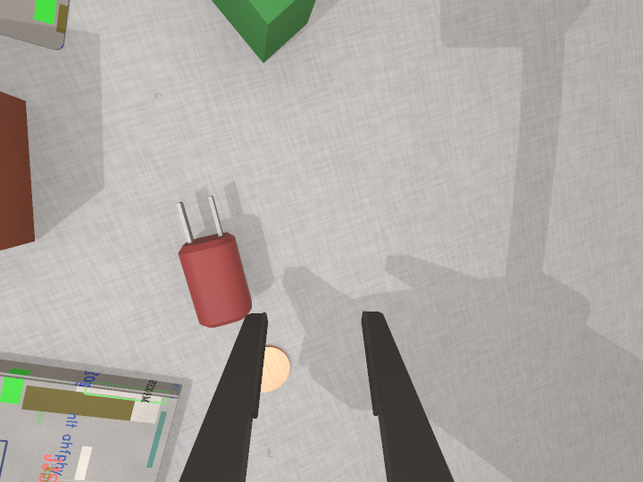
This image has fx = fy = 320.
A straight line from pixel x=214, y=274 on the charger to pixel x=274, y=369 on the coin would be 67 mm long.
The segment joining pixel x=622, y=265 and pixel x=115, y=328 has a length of 297 mm.
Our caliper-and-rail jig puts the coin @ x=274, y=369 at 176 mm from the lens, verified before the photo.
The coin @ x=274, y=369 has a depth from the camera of 176 mm.
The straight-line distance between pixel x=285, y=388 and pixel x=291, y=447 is 38 mm.
